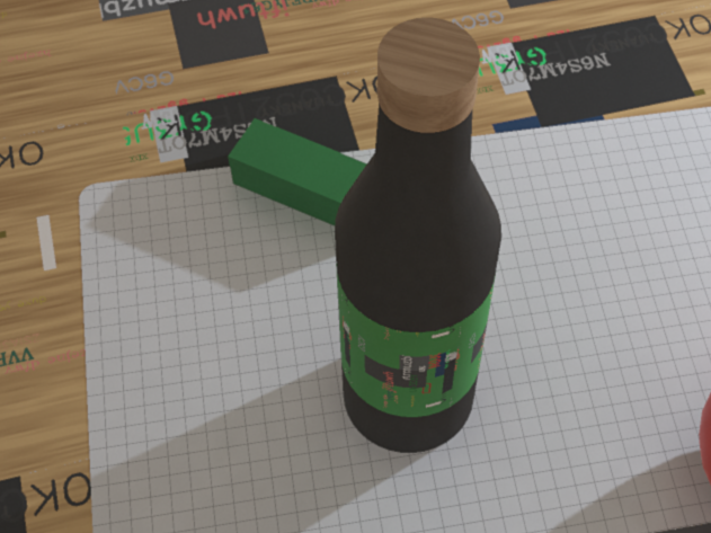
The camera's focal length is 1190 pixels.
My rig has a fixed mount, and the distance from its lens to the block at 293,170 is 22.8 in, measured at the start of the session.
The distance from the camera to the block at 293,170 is 22.8 in.
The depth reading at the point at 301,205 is 23.2 in.
